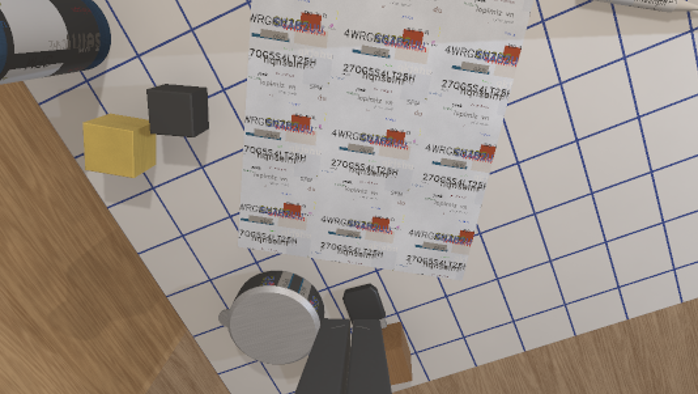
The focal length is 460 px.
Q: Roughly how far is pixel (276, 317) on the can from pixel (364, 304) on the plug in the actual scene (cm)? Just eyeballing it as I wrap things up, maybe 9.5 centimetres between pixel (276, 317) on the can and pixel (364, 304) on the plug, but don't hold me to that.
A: 8
